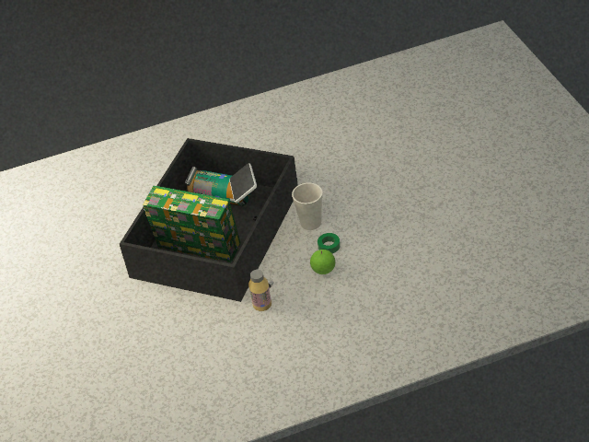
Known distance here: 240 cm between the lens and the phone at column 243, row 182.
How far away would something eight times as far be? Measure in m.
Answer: 19.2
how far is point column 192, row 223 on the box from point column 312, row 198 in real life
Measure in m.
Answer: 0.28
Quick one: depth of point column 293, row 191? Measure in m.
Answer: 2.39
